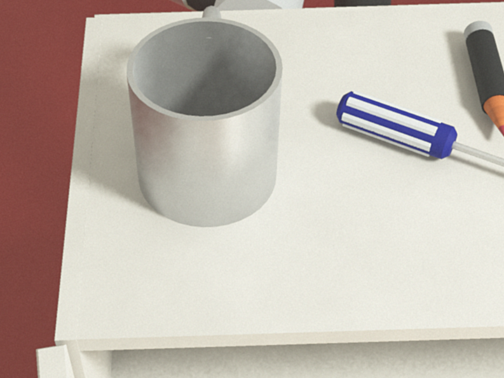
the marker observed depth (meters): 0.524
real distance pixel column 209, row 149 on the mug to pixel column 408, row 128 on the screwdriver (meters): 0.126
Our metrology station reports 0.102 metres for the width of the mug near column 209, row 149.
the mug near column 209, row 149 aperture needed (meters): 0.102
